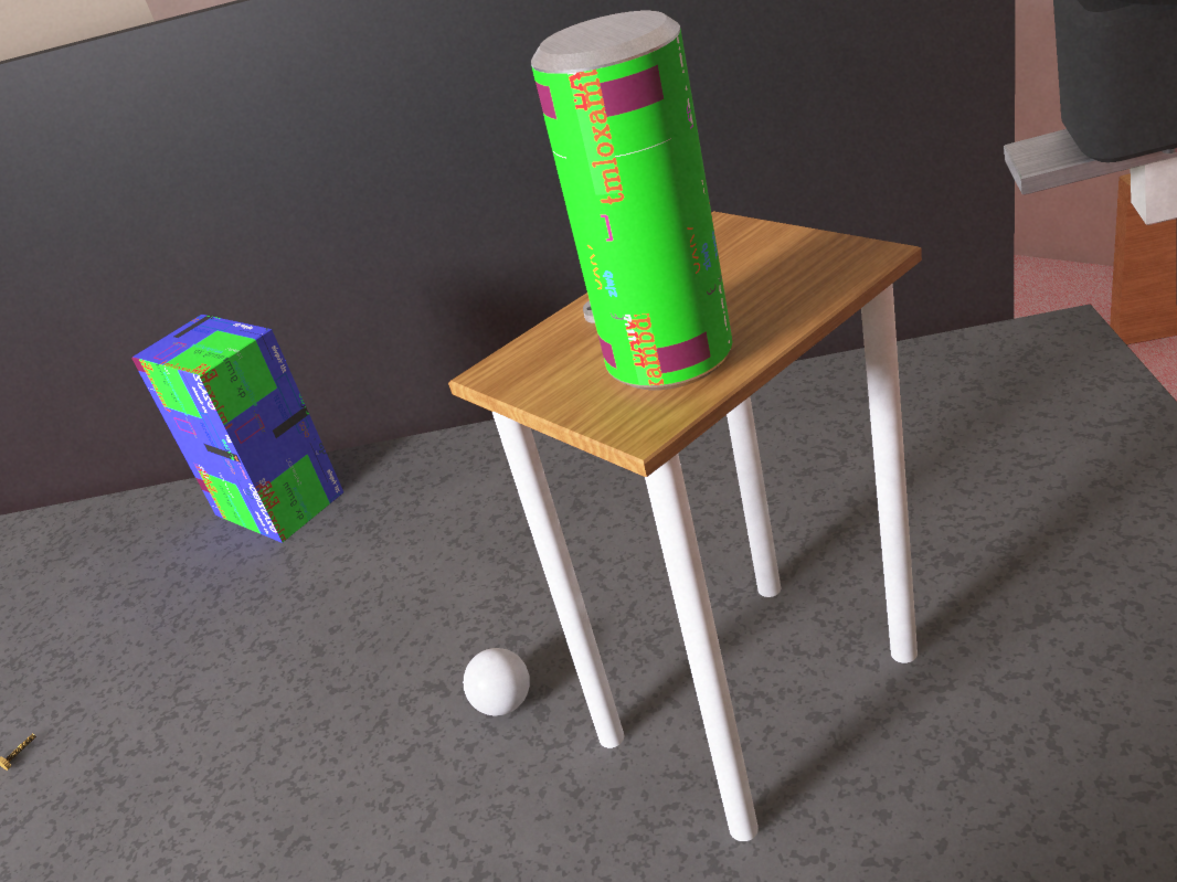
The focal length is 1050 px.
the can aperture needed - 5.1 centimeters
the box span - 18.3 centimeters
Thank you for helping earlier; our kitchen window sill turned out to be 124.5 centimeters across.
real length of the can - 13.8 centimeters
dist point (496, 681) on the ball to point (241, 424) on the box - 30.9 centimeters
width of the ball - 3.8 centimeters
